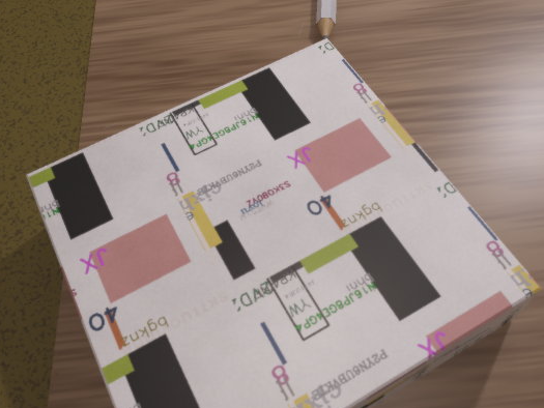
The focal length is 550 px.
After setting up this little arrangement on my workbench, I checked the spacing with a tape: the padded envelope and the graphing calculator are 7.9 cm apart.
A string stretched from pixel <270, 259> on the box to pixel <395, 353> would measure 4.9 cm.
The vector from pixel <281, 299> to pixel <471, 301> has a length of 5.9 cm.
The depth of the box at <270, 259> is 18.3 cm.
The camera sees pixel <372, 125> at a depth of 20.6 cm.
